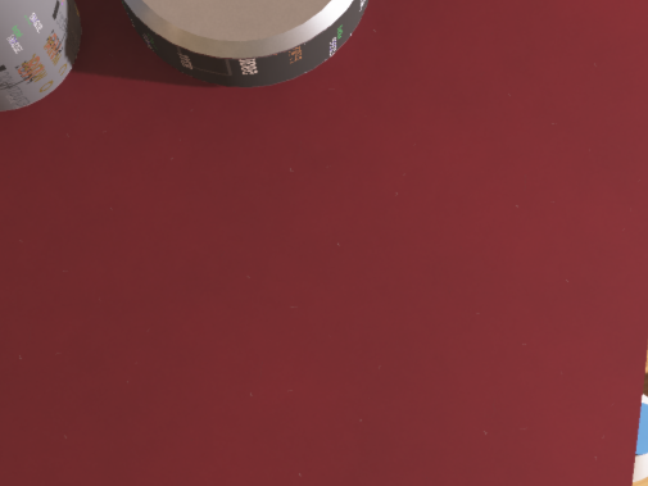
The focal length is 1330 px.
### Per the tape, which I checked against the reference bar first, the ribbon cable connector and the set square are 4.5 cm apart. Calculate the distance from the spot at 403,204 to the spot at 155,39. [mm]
94 mm.

